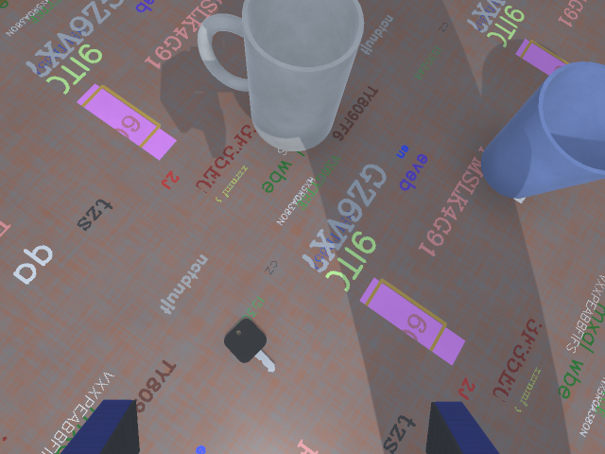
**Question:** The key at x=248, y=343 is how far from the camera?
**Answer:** 28 centimeters

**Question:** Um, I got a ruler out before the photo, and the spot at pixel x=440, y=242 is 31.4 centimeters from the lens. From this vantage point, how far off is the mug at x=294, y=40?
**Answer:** 28.8 centimeters

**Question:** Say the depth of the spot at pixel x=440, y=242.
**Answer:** 31.4 centimeters

